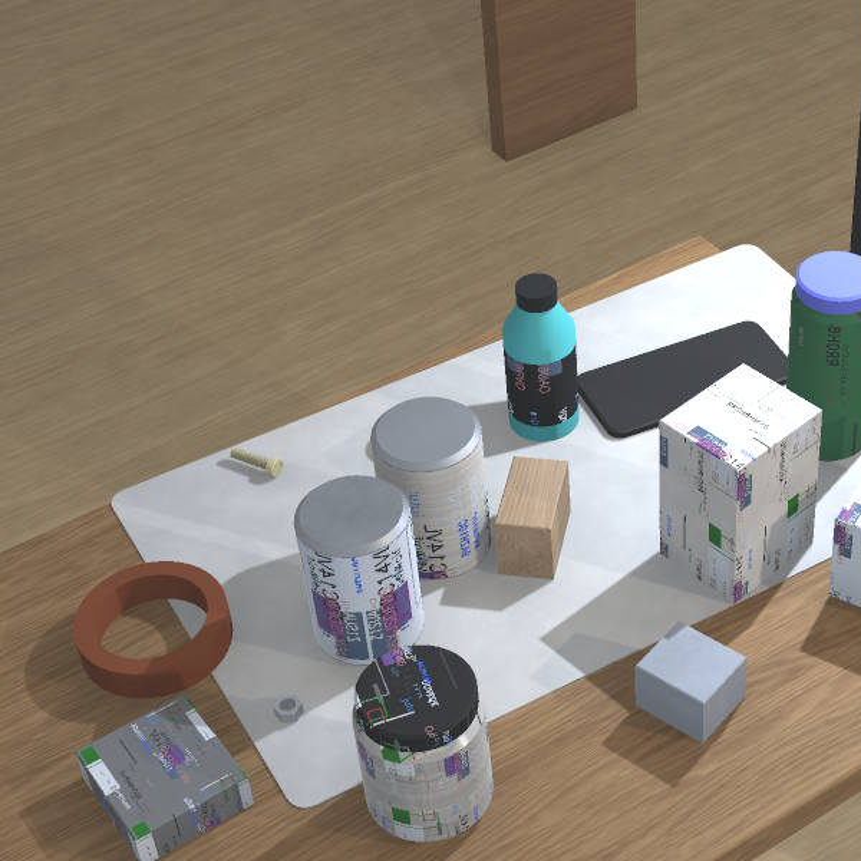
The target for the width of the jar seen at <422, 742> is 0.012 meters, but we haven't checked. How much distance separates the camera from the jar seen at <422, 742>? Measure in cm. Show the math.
True size ≈ 7.6 cm
Endpoints: (357, 751), (486, 735)
Size in the image = √((486 − 357)² + (751 − 735)²) = 130 px
Focal length ≈ 1860 px
Distance from the camera = focal length × true size ÷ size in the image = 1860 × 7.6 ÷ 130 = 108.7 cm
